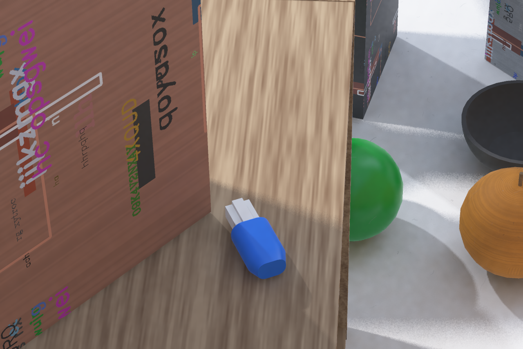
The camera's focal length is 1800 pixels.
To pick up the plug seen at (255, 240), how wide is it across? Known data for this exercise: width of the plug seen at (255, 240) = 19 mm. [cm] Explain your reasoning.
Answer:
Physical size = 1.9 cm (as stated)
No estimate is needed, so the answer is 1.9 cm.
